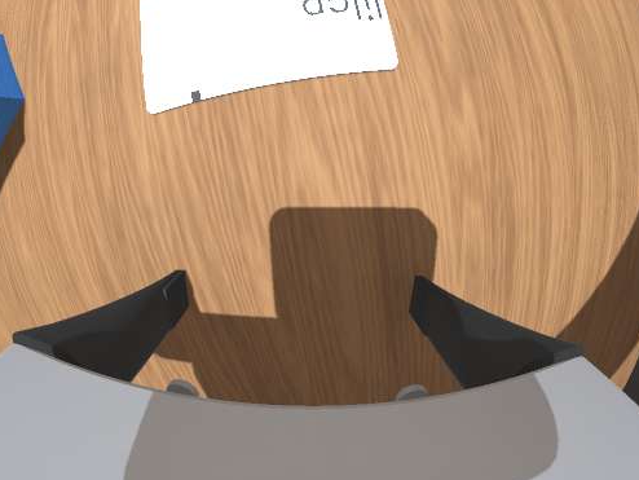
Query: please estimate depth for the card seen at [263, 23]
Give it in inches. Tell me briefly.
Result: 2.9 inches from the camera.
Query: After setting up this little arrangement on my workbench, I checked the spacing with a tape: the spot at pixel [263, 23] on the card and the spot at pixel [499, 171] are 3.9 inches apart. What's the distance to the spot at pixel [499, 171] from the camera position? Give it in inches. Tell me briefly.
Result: Depth: 3.7 inches.
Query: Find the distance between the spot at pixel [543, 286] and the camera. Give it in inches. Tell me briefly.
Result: 4.3 inches.
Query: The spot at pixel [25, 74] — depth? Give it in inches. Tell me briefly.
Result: It's 2.7 inches away.
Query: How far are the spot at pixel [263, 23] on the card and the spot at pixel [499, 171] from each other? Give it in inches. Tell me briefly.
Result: Straight line: 3.9 inches.
